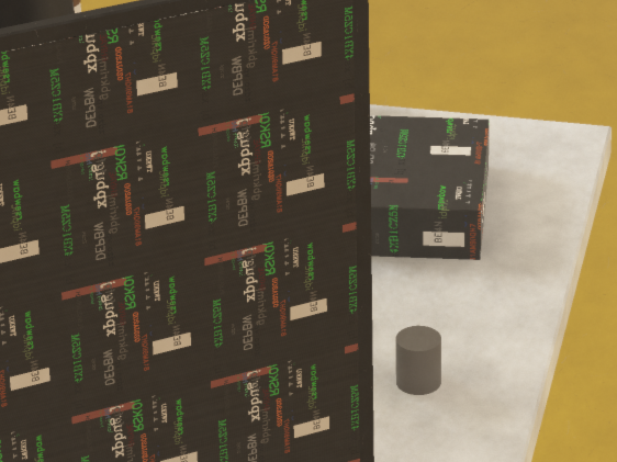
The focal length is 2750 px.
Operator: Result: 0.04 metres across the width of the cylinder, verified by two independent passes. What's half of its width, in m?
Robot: 0.02 metres.
